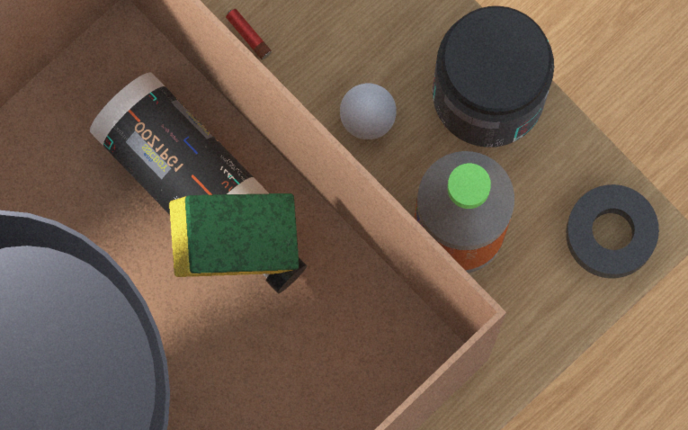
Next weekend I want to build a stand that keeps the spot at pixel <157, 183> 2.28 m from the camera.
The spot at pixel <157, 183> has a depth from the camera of 2.03 m.
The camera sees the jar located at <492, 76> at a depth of 1.99 m.
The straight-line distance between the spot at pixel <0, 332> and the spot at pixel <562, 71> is 1.26 m.
